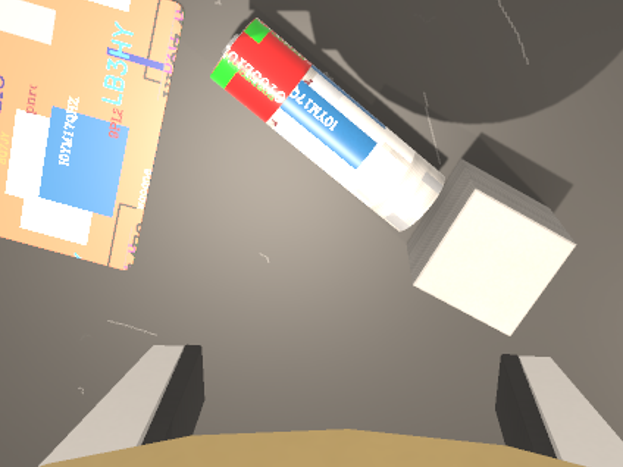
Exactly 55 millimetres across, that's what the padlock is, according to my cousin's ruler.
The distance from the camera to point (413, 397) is 254 millimetres.
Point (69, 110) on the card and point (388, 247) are 105 millimetres apart.
